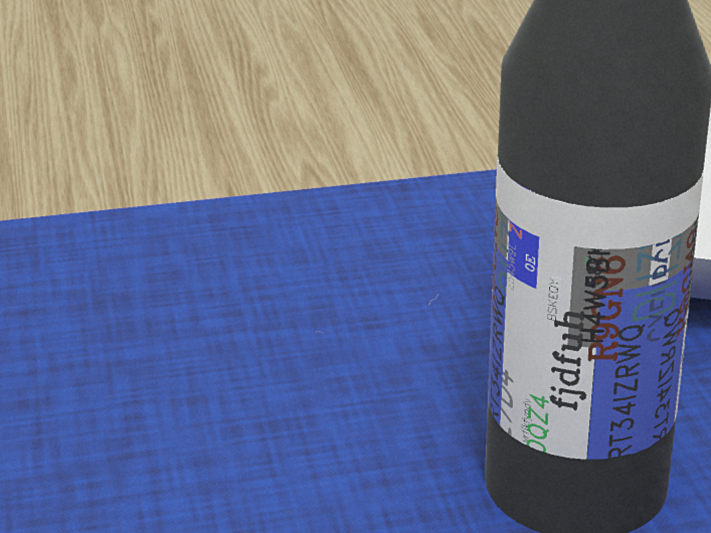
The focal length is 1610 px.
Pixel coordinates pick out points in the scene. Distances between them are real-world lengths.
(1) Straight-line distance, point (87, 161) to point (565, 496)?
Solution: 186.5 centimeters
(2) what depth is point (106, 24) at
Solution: 286.6 centimeters
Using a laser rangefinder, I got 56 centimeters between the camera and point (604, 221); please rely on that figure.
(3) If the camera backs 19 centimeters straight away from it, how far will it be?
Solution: 75 centimeters
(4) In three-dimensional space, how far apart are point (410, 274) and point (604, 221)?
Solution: 25.6 centimeters
